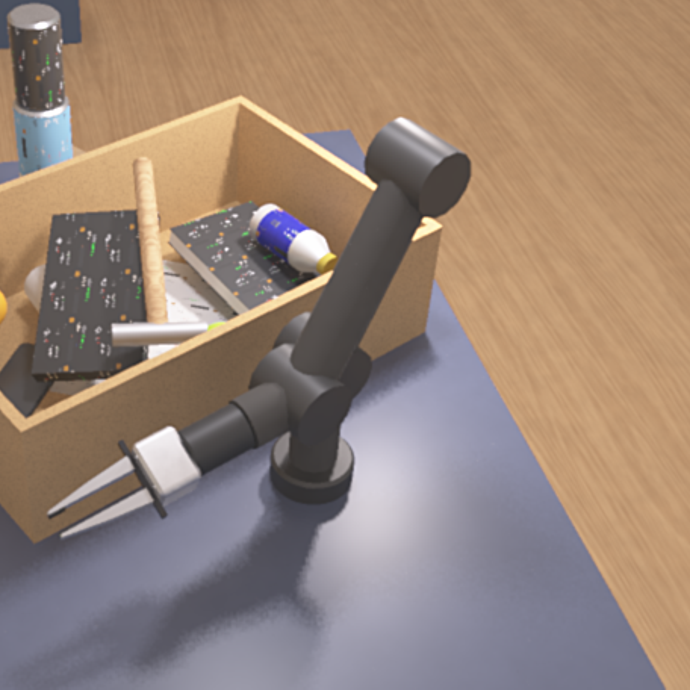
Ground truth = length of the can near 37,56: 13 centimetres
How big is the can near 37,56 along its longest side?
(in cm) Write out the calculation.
Real span: about 13.0 cm (from the question)
So the length is 13.0 cm.
